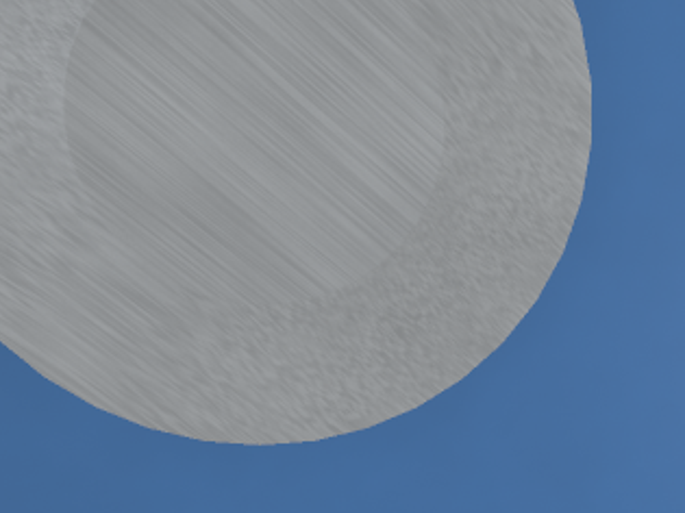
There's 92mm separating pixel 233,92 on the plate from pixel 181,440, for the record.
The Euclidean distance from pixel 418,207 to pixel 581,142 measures 42mm.
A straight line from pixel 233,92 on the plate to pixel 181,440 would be 92mm long.
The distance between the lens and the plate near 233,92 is 193mm.
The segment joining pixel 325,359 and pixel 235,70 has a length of 71mm.
